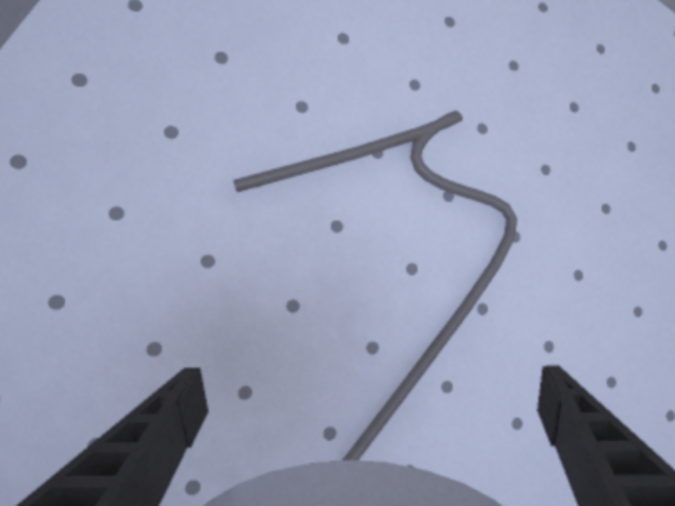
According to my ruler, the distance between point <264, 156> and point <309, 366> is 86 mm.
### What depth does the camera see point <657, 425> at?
220 mm

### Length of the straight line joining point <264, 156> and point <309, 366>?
86 mm

